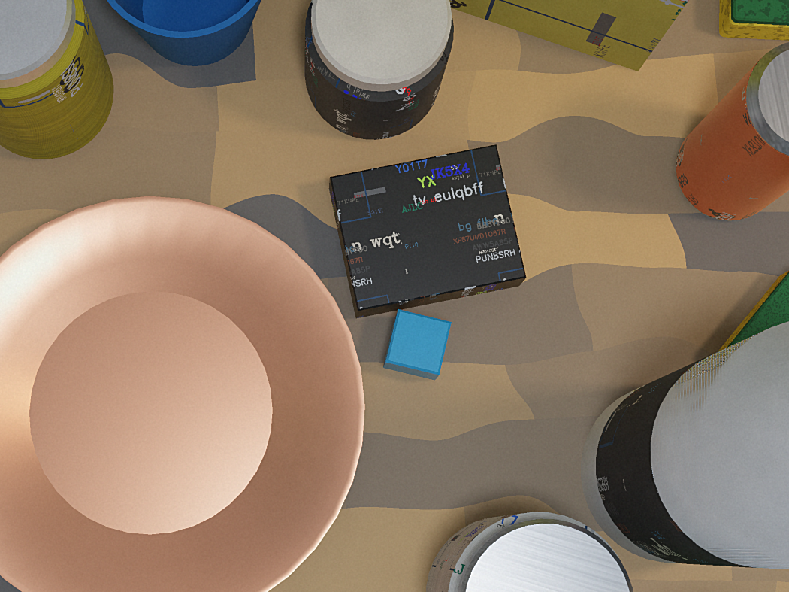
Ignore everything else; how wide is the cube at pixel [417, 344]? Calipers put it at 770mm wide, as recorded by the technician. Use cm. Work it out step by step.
770mm can't be right, so I'll go by the picture.
Depth ≈ 74.5 cm
Endpoints: (390, 338), (444, 351)
Apparent size = √((444 − 390)² + (351 − 338)²) = 56 px
Focal length ≈ 1540 px
Actual size = depth × apparent size ÷ focal length = 74.5 × 56 ÷ 1540 = 2.7 cm
